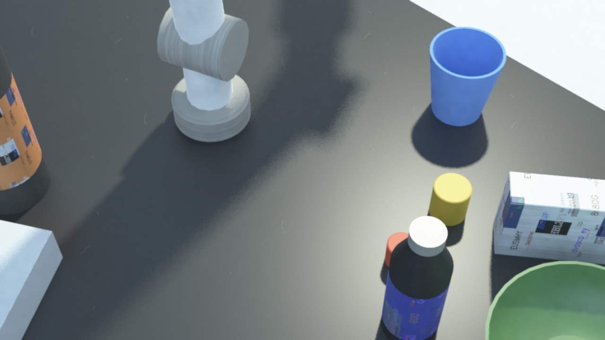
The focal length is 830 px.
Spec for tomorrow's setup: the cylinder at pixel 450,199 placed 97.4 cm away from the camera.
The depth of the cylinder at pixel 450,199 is 80.8 cm.
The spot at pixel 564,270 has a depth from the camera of 75.5 cm.
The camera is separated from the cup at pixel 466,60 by 92.3 cm.
